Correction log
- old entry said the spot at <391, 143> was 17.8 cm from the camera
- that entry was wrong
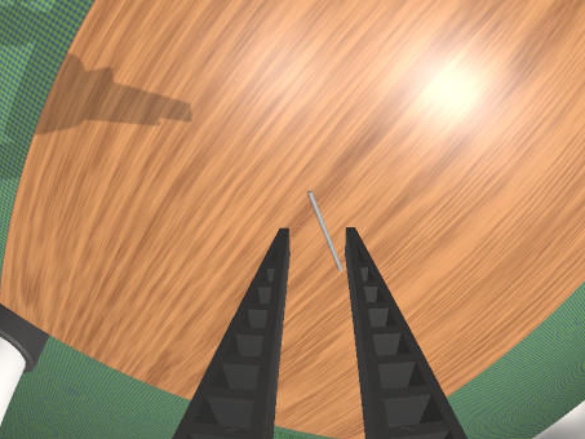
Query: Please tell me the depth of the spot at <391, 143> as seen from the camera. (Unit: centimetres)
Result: Close to 23 cm.
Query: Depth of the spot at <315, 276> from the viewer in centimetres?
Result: Close to 28.7 cm.
